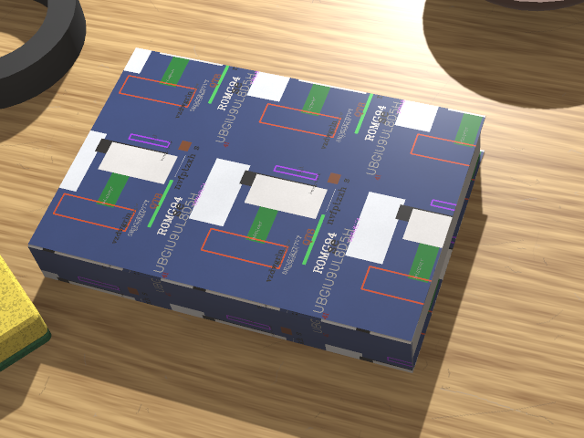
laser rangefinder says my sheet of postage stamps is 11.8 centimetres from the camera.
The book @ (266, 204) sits 58.1 centimetres from the camera.
